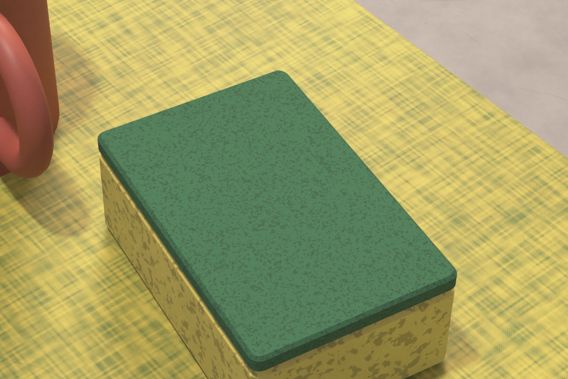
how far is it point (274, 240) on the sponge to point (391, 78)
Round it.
5 in

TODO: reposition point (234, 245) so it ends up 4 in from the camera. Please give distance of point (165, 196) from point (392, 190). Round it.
4 in

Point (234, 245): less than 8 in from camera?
no

